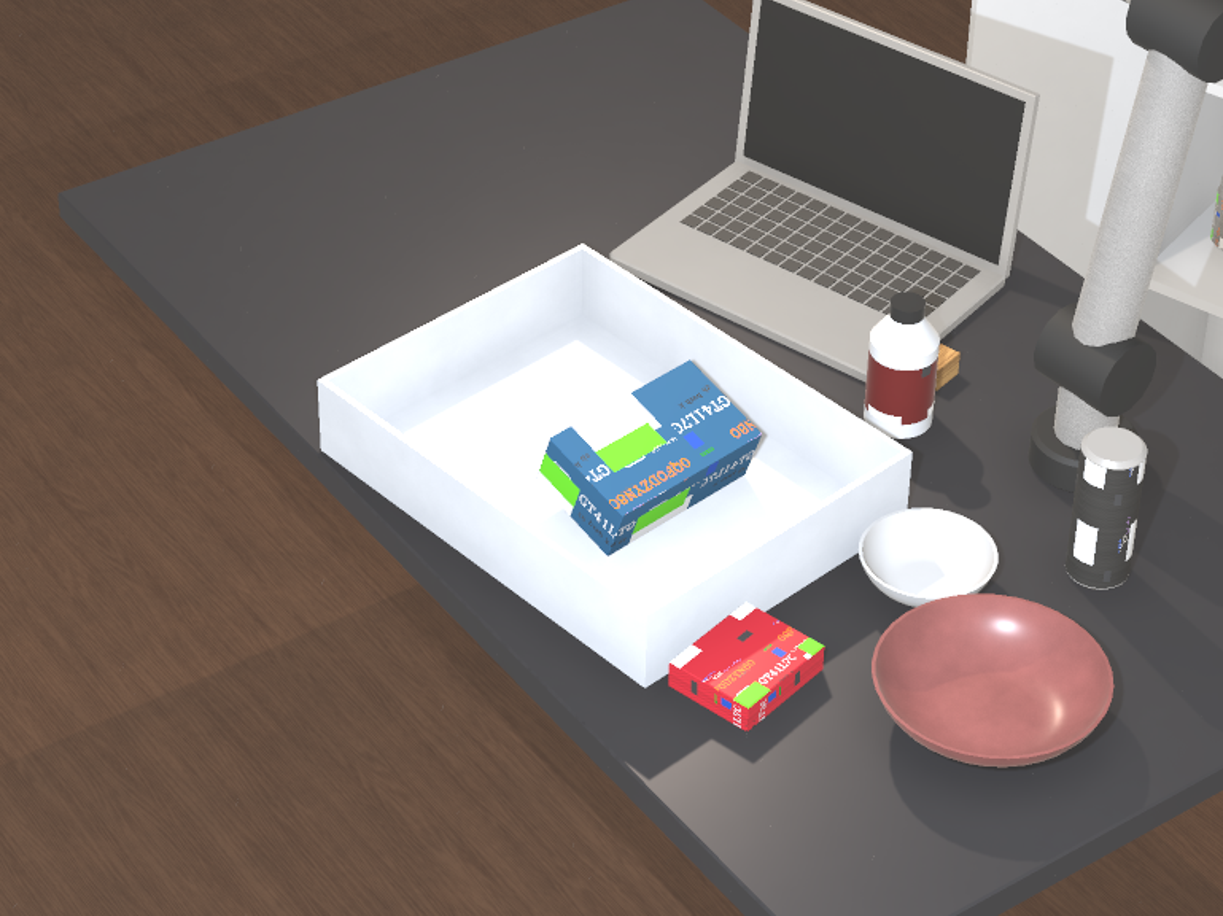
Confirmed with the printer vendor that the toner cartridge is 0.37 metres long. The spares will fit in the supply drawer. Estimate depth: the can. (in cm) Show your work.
Physical size: about 5.1 cm
Endpoints: (1074, 503), (1137, 512)
Apparent size = sqrt((1137 - 1074)^2 + (512 - 503)^2) = 64 px
Focal length: about 3160 px
Distance from the camera = focal length * physical size / apparent size = 3160 * 5.1 / 64 = 251.8 cm
